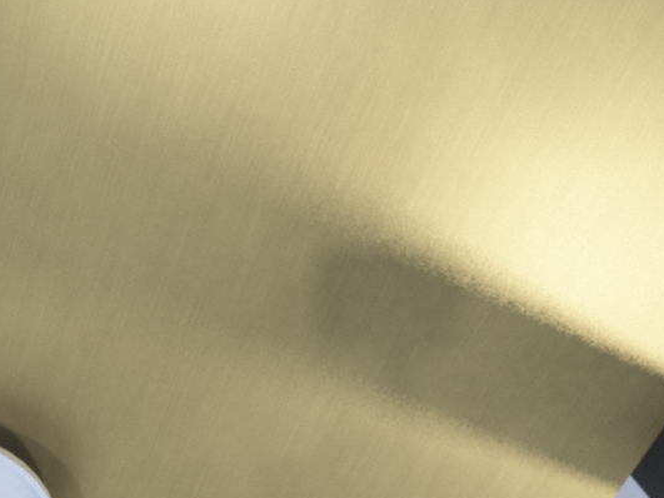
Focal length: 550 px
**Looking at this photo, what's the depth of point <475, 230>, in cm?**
Depth: 23.8cm.

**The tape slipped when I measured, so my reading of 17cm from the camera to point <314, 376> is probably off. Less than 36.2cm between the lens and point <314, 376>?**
Yes

